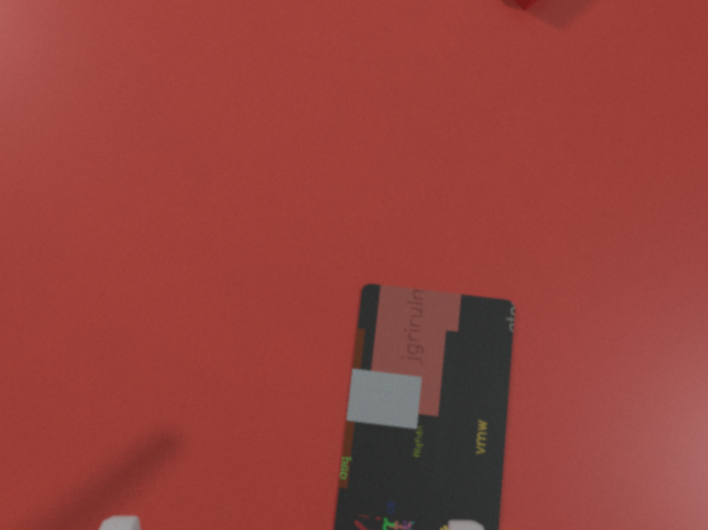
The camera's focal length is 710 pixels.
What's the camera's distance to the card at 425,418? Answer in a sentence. The depth of the card at 425,418 is 242 millimetres.
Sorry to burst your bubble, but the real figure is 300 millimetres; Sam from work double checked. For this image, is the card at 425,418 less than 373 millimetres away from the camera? yes
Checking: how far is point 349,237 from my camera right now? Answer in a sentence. Along the camera's viewing axis, point 349,237 is 315 millimetres out.
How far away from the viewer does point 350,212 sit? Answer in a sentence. The z-distance from the camera to point 350,212 is 317 millimetres.
